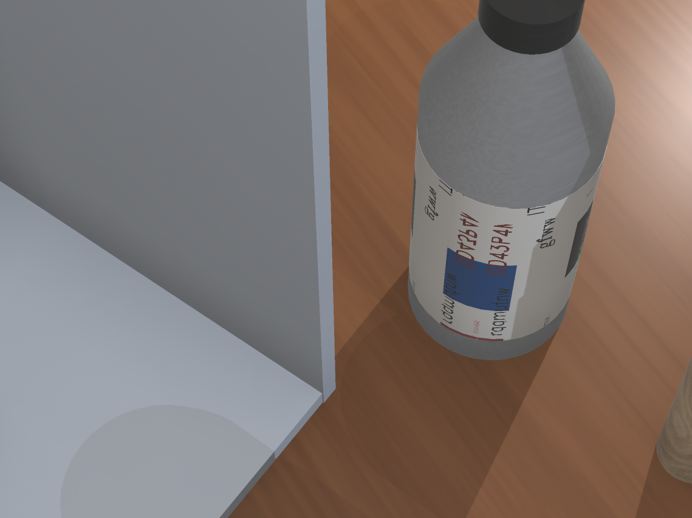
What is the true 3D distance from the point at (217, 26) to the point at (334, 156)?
211 millimetres
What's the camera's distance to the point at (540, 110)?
433 millimetres
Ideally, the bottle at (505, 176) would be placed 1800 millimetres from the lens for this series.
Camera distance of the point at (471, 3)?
637 millimetres
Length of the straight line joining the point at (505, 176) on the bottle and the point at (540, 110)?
24 millimetres
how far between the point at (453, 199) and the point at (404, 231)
109 millimetres
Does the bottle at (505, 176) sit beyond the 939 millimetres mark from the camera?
No
